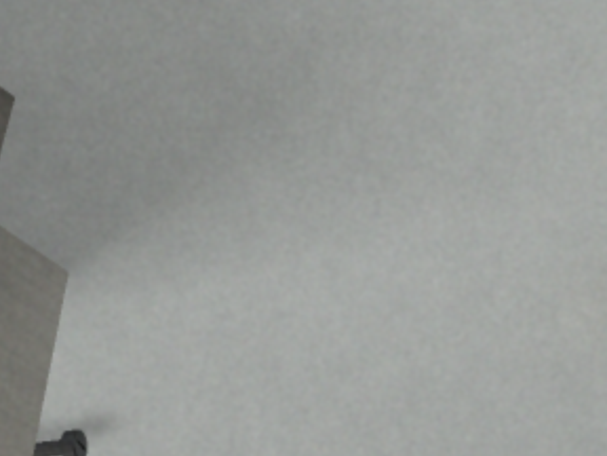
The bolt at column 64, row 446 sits 27.5 cm from the camera.
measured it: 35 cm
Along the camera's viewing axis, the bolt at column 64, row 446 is 35 cm out.
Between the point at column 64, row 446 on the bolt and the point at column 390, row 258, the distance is 12.7 cm.
